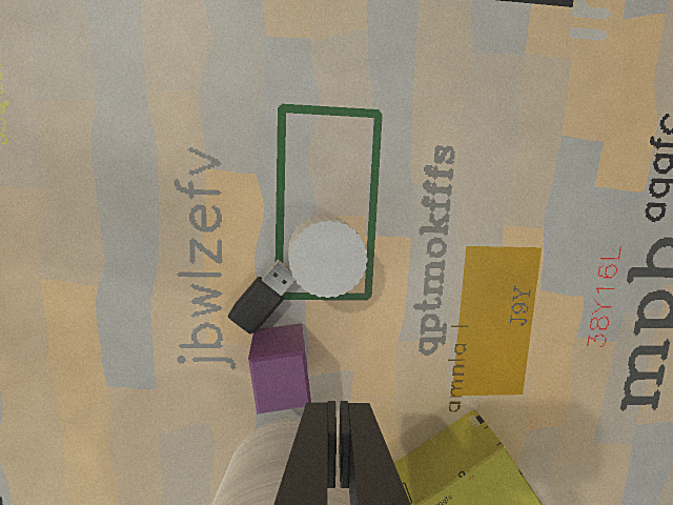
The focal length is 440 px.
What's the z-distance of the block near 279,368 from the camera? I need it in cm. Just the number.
17.9
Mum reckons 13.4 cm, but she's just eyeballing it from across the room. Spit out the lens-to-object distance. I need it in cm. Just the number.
17.9
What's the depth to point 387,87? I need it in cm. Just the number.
19.7
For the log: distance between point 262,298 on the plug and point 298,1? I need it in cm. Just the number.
13
